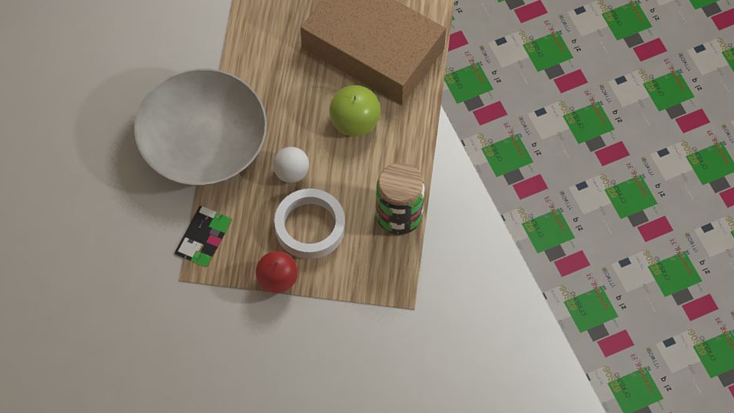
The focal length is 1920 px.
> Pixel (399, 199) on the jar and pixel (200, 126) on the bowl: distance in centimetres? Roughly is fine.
around 36 centimetres
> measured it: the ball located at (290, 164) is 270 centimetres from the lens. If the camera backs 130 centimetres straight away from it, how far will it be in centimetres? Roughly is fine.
400 centimetres
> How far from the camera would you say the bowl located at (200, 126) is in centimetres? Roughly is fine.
around 278 centimetres
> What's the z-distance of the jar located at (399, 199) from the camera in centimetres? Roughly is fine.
around 261 centimetres
